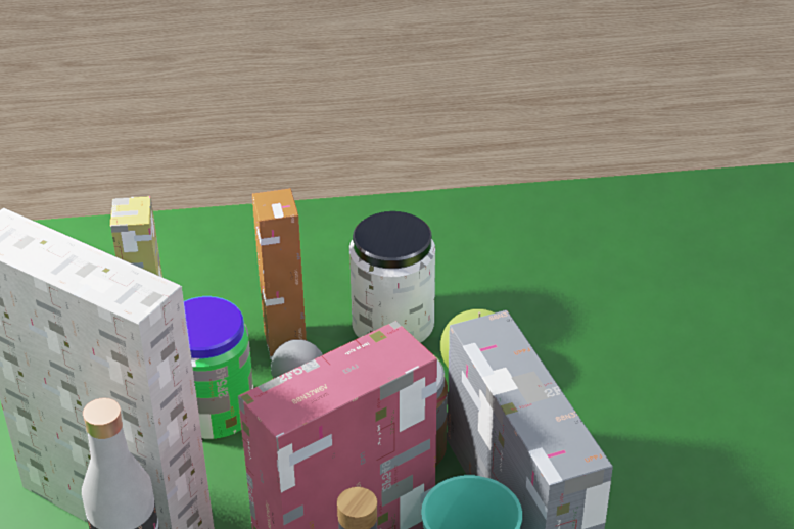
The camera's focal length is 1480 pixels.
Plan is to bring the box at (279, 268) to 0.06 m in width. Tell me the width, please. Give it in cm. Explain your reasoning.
Distance: about 150.0 cm
Endpoints: (260, 275), (302, 272)
Apparent span = sqrt((302 - 260)^2 + (275 - 272)^2) = 42 px
Actual span = distance * apparent span / focal length = 150.0 * 42 / 1480 = 4.3 cm
